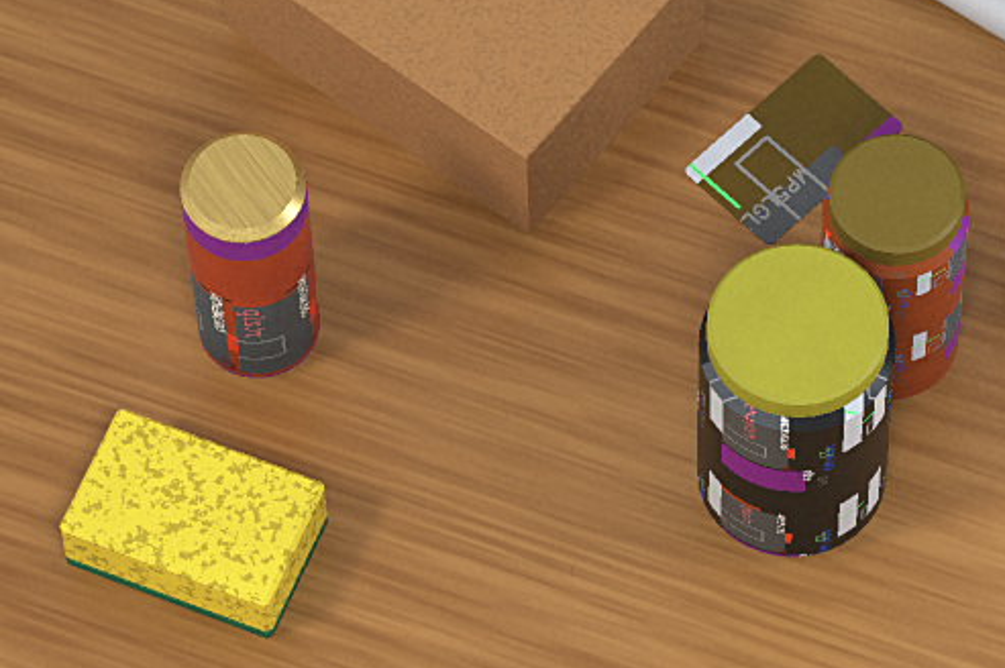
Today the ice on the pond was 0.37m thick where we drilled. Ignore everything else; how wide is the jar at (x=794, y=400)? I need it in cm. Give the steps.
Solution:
Depth ≈ 274.6 cm
Edges: (698, 401), (891, 401)
Span in pixels = 891 - 698 = 193 px
Focal length ≈ 6600 px
Real span = depth × span in pixels / focal length = 274.6 × 193 / 6600 = 8.0 cm
